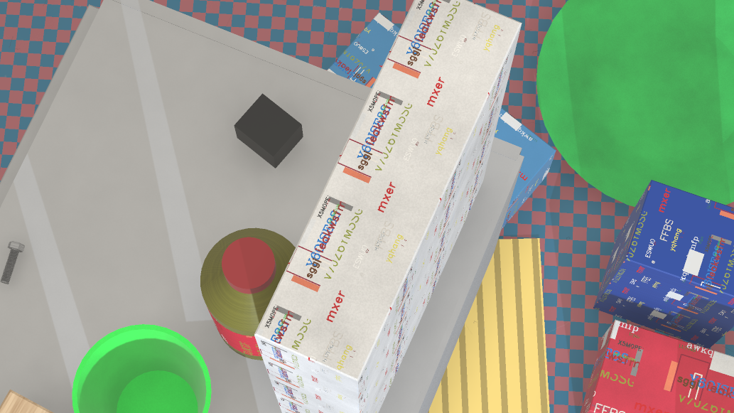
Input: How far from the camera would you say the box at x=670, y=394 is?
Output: The depth is 1213 mm.
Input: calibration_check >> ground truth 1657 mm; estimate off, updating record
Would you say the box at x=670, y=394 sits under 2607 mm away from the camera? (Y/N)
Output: Y.
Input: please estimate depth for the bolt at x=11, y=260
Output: That's 1419 mm.
